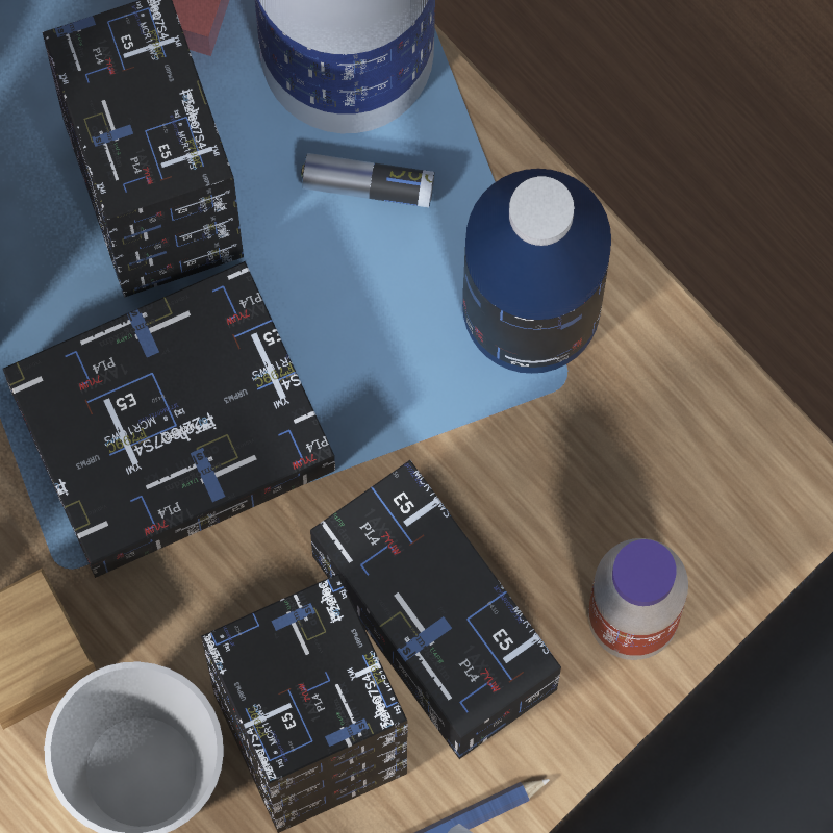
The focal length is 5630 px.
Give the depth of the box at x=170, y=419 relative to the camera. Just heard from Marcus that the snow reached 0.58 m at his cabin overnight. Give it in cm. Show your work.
Real size ≈ 13.1 cm
Opposite edges: (48, 473), (292, 364)
Size in the image = sqrt((292 - 48)^2 + (473 - 364)^2) = 267 px
Depth = focal length * real size / size in the image = 5630 * 13.1 / 267 = 276.2 cm
